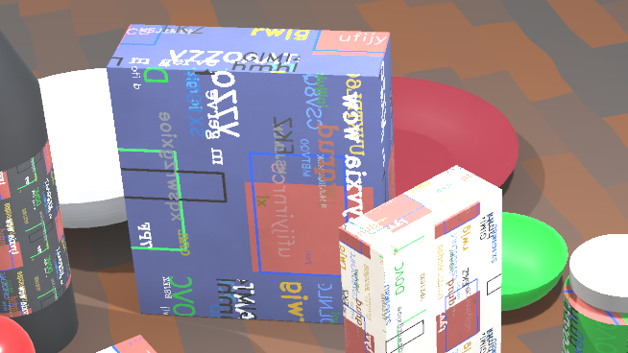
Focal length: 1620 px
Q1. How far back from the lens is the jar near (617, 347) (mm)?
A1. 914 millimetres

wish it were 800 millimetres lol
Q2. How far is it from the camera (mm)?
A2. 914 millimetres

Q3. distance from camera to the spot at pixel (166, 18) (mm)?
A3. 1500 millimetres

